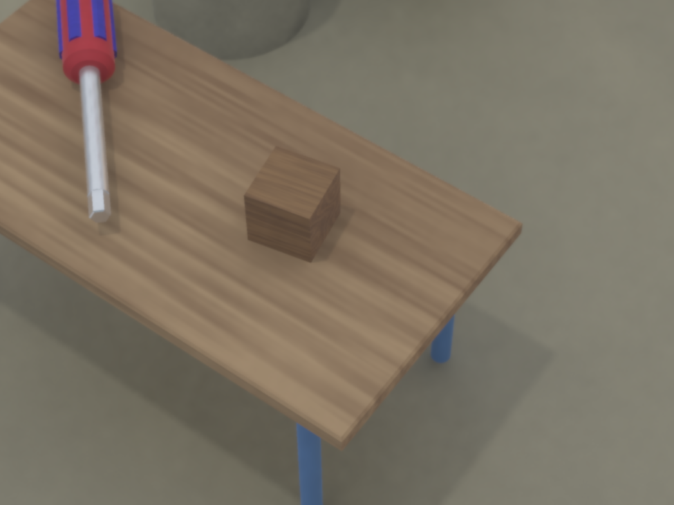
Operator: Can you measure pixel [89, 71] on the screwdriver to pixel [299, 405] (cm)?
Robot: Approximately 16.5 cm
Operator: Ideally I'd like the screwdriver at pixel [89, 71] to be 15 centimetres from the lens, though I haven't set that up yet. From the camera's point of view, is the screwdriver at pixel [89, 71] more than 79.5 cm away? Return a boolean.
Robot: False
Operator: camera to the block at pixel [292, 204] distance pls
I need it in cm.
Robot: Approximately 50 cm
